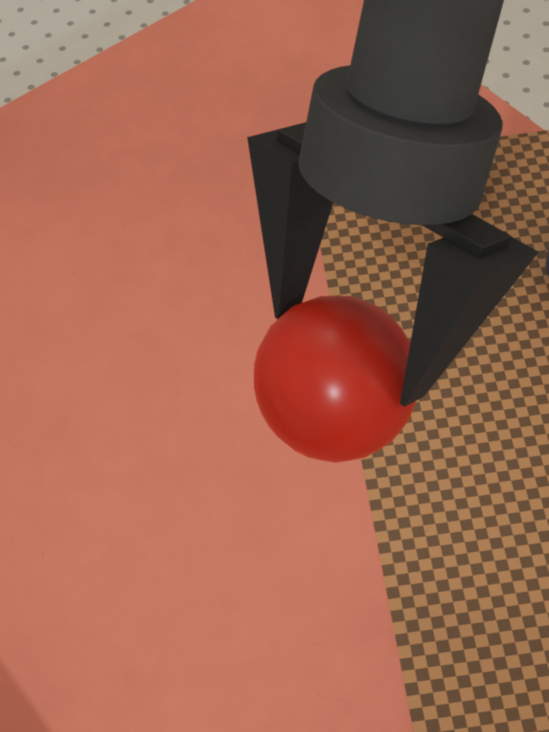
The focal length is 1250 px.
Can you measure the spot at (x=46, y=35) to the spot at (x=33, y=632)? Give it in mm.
Around 1549 millimetres.
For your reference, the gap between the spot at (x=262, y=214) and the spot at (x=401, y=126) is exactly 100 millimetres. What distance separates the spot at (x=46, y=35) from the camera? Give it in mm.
The depth is 2023 millimetres.
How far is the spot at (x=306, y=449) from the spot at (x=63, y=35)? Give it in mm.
I get 1615 millimetres.
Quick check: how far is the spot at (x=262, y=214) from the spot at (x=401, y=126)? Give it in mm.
It's 100 millimetres.
